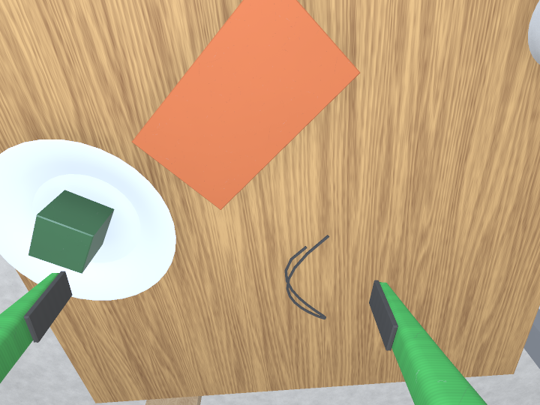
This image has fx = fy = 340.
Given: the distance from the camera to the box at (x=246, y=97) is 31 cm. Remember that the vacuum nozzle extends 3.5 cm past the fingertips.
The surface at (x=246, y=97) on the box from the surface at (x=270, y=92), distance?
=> around 2.2 cm
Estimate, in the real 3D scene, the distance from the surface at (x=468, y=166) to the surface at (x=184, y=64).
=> around 31.9 cm
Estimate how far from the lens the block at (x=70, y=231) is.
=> around 34.7 cm
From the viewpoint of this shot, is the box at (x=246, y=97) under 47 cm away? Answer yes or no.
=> yes
